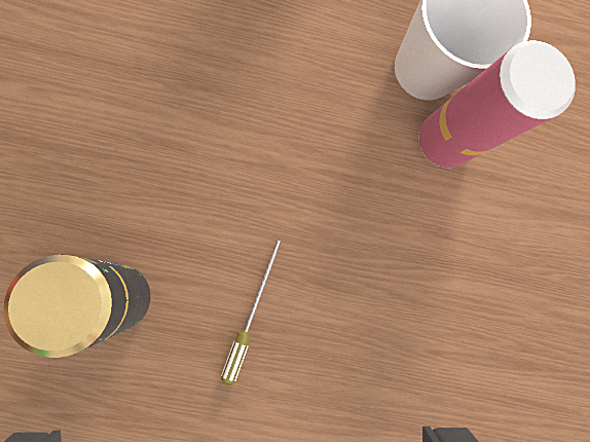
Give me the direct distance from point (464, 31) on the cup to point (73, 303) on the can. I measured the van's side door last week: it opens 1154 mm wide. approximately 379 mm
